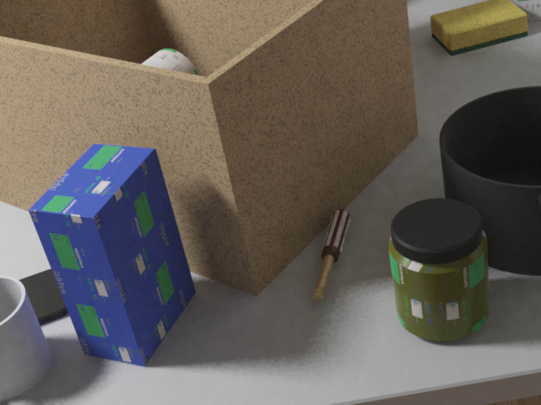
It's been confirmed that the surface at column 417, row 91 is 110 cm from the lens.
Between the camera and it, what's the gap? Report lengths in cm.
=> 110 cm.
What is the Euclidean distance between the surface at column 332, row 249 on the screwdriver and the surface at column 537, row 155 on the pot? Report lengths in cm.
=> 23.9 cm.
